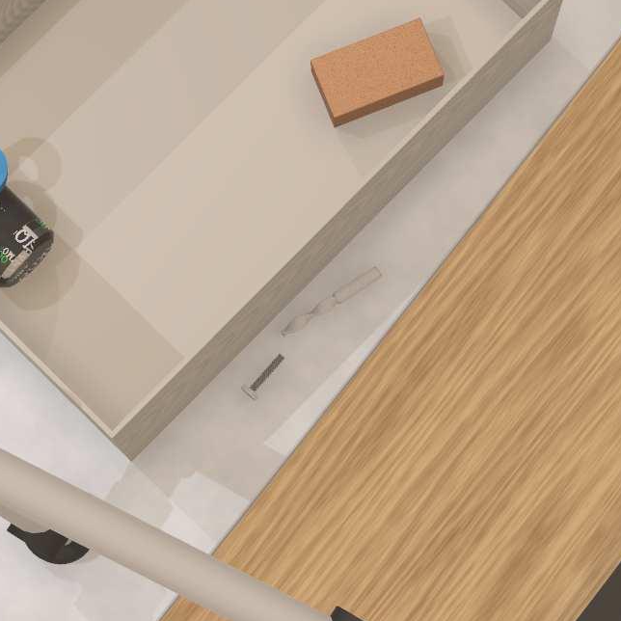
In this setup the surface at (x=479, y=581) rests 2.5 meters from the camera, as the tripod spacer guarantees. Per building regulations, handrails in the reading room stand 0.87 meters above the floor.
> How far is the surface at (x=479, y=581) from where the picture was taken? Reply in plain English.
I'll go with the given 2.5 meters.
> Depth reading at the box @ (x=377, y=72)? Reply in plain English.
The camera is 1.95 meters from the box @ (x=377, y=72).
